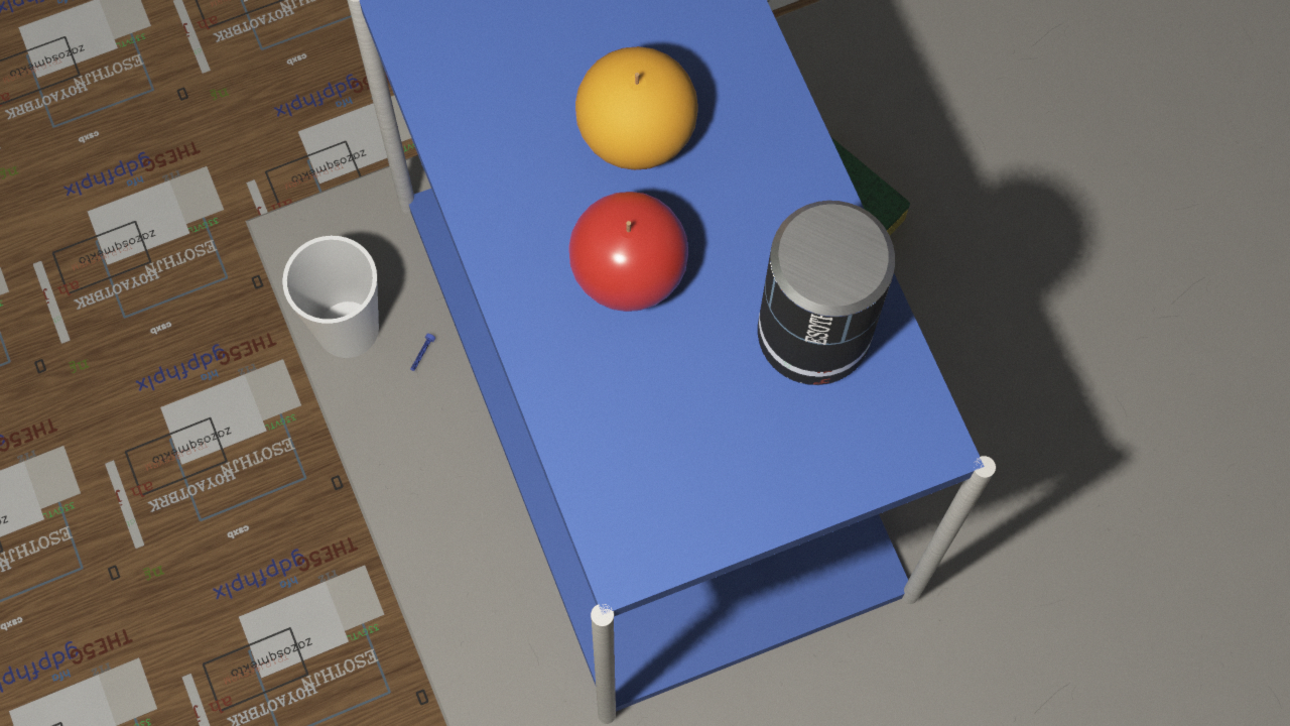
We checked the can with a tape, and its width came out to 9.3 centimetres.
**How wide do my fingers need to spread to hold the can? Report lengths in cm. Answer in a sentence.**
Edge to edge, the can spans 9.3 centimeters.

